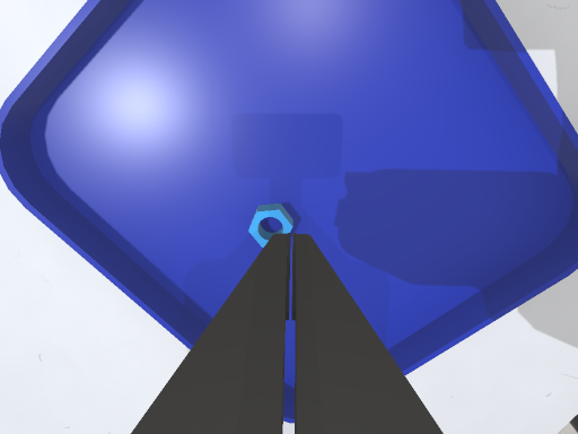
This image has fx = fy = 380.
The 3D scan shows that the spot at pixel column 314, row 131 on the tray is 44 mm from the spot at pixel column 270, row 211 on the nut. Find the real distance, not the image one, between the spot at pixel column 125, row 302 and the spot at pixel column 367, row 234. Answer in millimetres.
144
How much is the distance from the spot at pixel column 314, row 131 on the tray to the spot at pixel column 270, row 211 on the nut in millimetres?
44
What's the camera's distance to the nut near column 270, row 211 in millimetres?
188
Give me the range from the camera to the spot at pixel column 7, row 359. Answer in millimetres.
241
